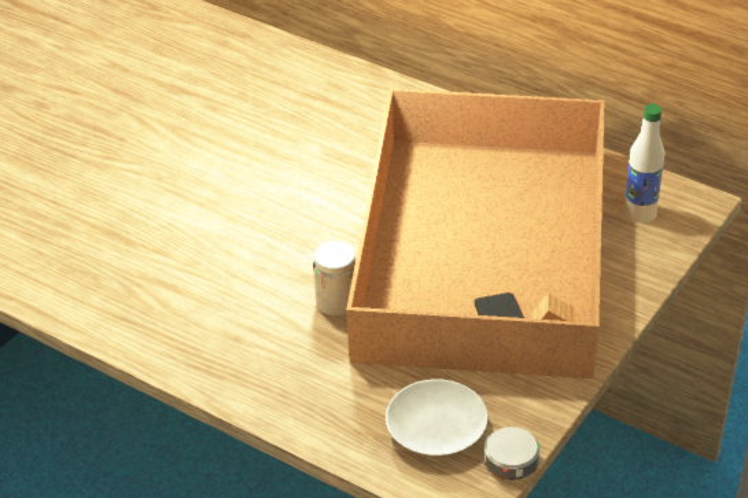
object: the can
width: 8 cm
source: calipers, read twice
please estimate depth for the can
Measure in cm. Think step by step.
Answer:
True span = 8.0 cm, as given
Opposite edges: (485, 453), (538, 453)
Span in pixels = 538 - 485 = 53 px
Focal length ≈ 1550 px
Depth = focal length · true span / span in pixels = 1550 · 8.0 / 53 = 234.0 cm
